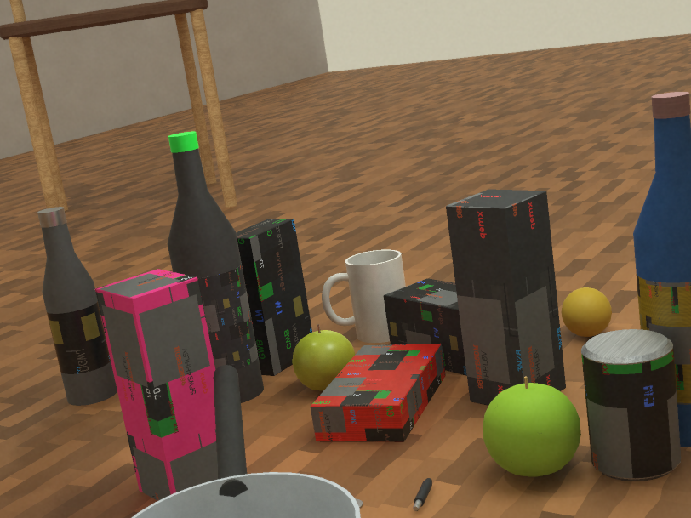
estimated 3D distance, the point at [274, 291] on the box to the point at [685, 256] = 21 inches
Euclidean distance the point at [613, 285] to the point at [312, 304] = 17 inches
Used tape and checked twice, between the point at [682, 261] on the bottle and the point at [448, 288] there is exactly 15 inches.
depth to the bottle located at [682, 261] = 34 inches
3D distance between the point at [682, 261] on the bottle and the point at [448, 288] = 15 inches
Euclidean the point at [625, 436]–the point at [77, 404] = 26 inches
